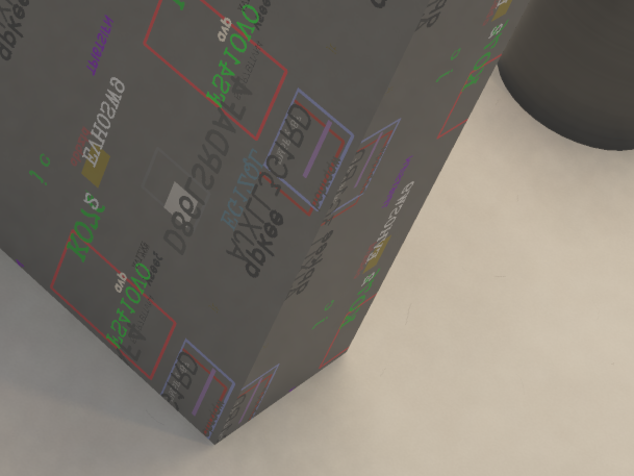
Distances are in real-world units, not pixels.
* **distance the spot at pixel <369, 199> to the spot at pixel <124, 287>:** 3 in
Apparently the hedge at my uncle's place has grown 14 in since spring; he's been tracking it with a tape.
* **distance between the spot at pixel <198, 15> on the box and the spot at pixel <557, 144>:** 10 in
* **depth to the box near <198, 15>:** 23 in
